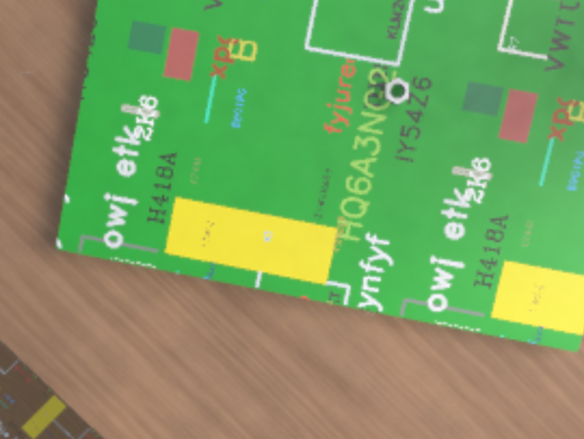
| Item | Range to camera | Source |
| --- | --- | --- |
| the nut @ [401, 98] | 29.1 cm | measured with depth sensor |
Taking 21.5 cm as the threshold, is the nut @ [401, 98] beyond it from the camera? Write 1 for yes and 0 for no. 1
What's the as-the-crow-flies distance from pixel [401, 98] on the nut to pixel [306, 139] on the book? 3.8 cm.
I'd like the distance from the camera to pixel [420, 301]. 30.4 cm.
